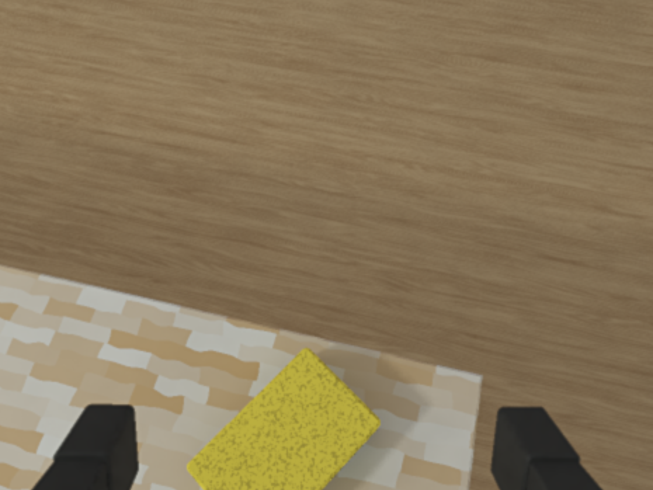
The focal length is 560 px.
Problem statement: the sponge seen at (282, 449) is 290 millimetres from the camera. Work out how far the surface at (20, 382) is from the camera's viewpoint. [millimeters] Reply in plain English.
Seen from the camera, the surface at (20, 382) lies at a depth of 331 millimetres.
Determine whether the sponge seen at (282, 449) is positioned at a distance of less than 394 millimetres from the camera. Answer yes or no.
yes
